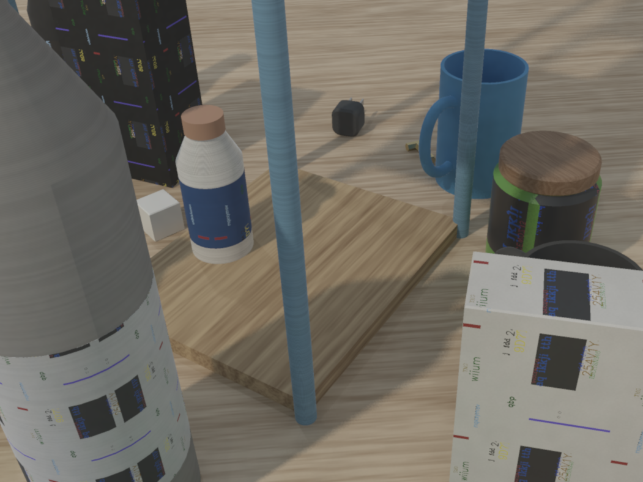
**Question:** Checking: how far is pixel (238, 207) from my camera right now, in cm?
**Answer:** It's about 57 cm away.

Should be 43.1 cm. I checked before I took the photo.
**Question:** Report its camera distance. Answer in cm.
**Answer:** 43.1 cm.

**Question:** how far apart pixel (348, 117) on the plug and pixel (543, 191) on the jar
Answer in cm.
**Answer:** Straight line: 21.7 cm.

